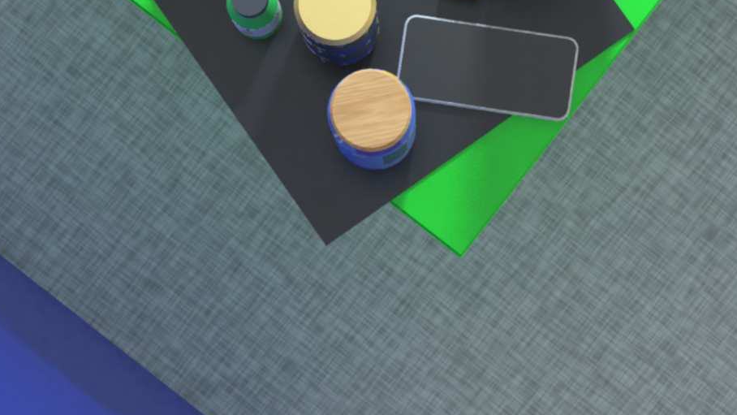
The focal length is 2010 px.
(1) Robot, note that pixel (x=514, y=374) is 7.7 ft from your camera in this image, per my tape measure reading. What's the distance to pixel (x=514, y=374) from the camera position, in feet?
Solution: 7.7 ft
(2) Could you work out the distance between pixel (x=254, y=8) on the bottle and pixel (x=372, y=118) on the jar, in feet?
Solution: 0.5 ft
